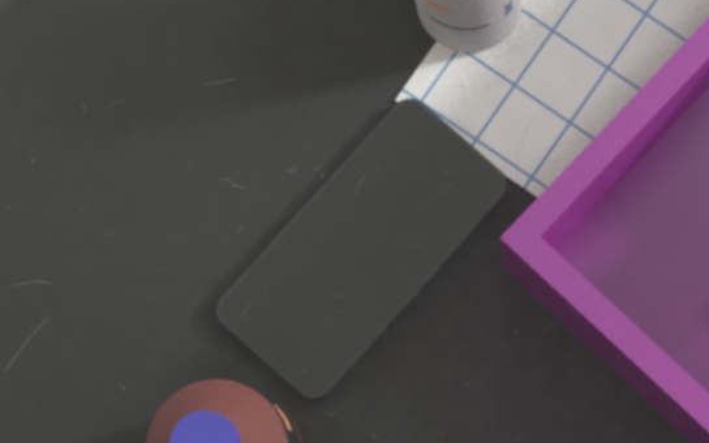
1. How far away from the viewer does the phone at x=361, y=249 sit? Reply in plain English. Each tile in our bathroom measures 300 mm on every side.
Looks like 1245 mm.
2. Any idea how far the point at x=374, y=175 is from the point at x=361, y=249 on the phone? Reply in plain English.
I get 38 mm.
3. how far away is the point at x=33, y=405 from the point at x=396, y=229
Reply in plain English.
That's roughly 200 mm.
